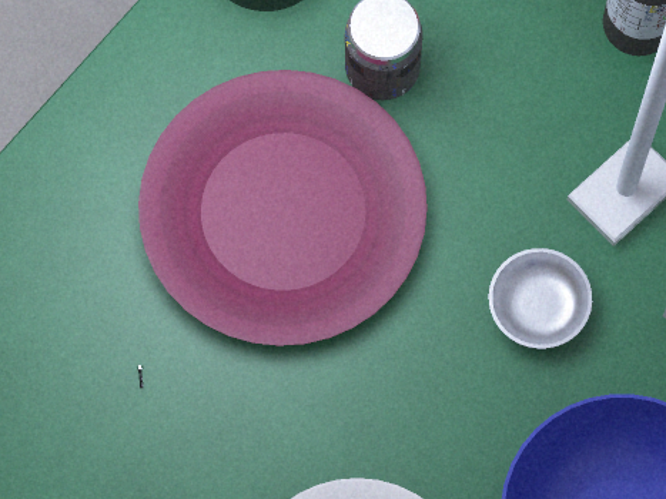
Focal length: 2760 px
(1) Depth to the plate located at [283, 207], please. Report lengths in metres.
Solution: 2.27 m.
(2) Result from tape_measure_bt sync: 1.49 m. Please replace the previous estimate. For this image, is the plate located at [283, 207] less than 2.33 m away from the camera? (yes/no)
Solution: Yes.
